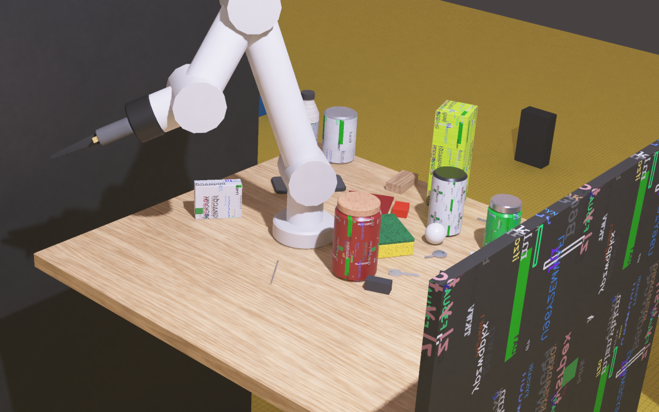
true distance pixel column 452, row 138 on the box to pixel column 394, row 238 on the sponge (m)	0.26
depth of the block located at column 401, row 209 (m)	2.03
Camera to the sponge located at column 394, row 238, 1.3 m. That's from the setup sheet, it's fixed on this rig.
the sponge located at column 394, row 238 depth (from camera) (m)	1.3
